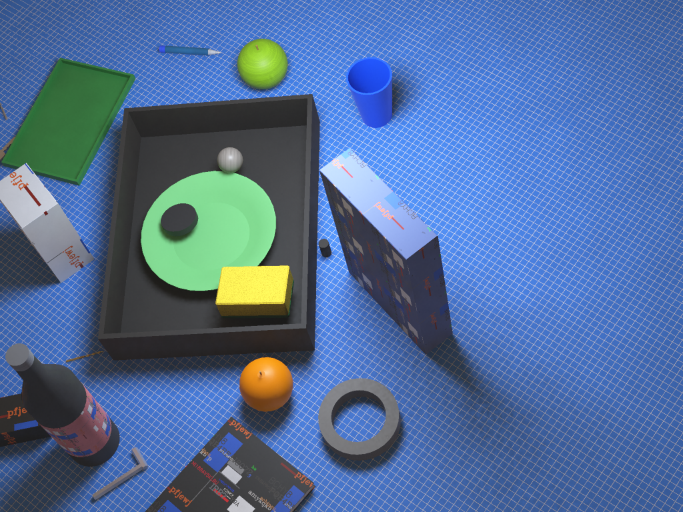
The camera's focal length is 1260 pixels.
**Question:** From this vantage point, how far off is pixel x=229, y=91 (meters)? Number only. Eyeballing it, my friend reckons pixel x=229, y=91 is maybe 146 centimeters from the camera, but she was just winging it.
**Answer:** 2.07

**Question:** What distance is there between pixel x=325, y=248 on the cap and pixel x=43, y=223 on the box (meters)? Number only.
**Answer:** 0.41

